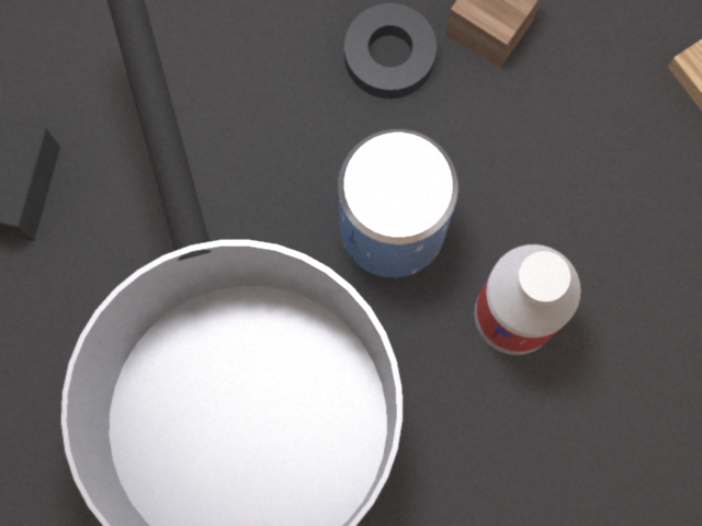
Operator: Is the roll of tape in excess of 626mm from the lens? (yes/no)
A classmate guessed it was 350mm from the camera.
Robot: Yes.
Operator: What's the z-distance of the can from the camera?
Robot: 734mm.
